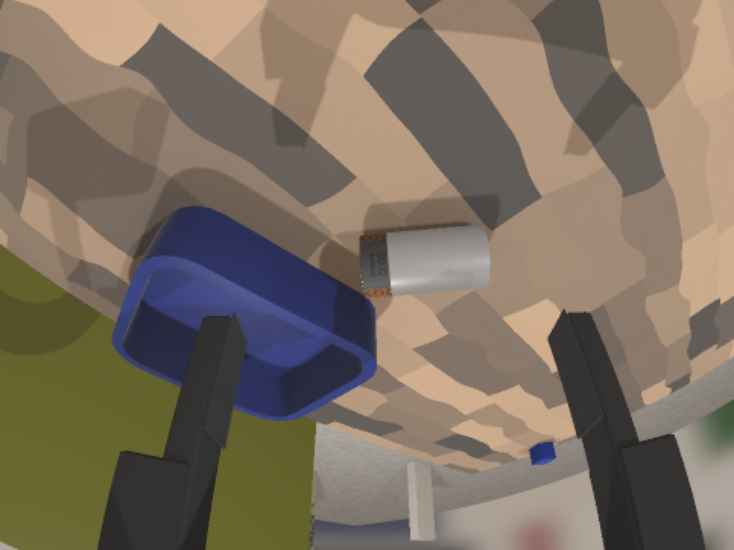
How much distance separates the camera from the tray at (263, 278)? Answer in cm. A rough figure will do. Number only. 15
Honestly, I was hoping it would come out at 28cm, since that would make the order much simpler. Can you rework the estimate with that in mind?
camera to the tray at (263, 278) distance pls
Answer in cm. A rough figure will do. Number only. 15
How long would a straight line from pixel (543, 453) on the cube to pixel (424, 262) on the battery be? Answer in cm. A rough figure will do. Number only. 33
